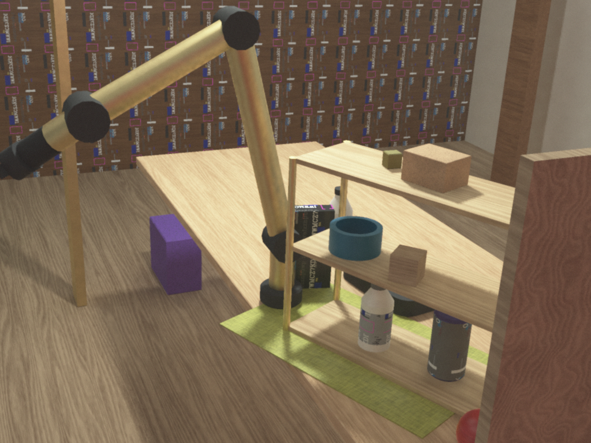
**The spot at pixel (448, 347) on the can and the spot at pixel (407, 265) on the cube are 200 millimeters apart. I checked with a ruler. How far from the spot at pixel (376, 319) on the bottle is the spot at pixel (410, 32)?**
4648 millimeters

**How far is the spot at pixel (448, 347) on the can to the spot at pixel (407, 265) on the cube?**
200 millimeters

